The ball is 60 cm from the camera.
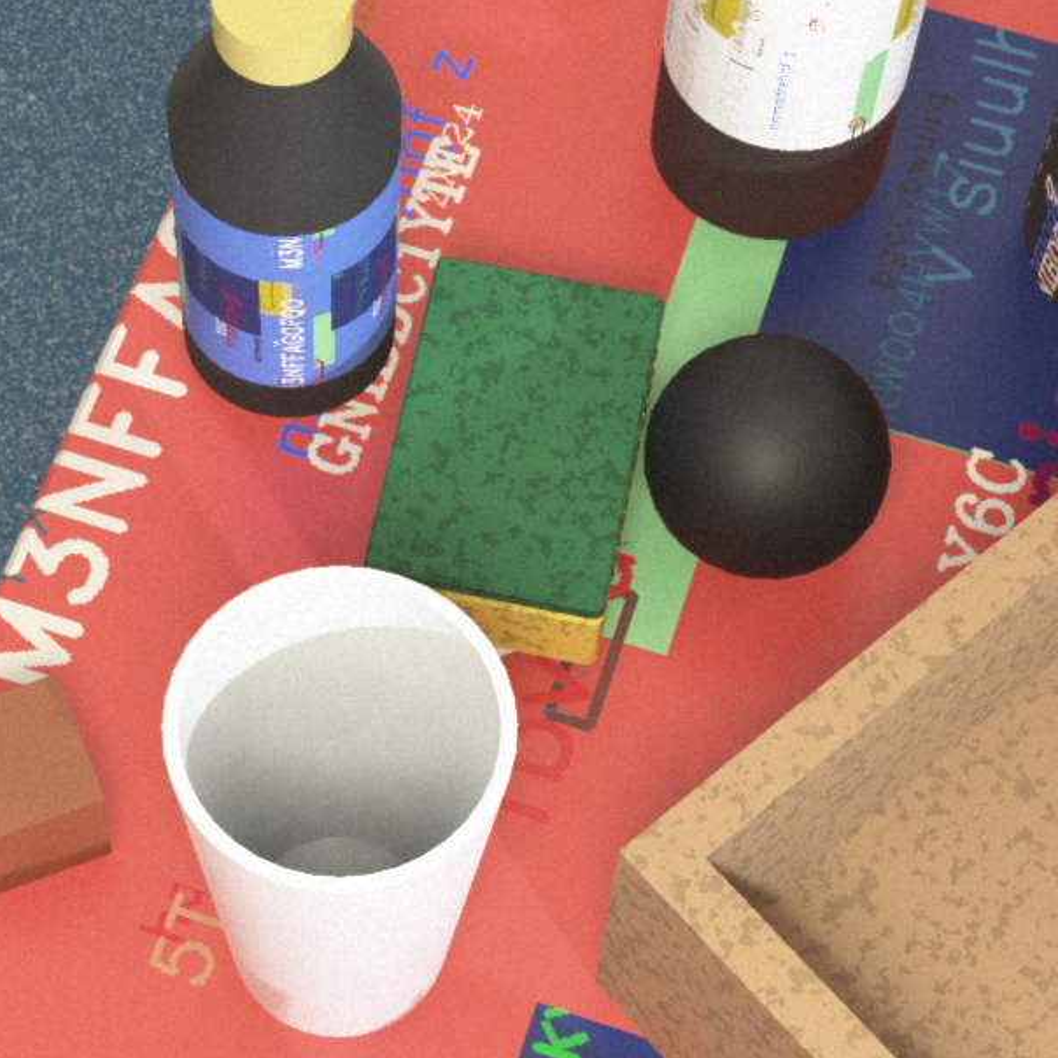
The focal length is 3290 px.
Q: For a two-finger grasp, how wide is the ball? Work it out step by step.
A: Depth = 60.0 cm (your figure)
Edges: (679, 369), (854, 544)
Size in pixels = sqrt((854 - 679)**2 + (544 - 369)**2) = 247 px
Physical size = depth * size in pixels / focal length = 60.0 * 247 / 3290 = 4.5 cm
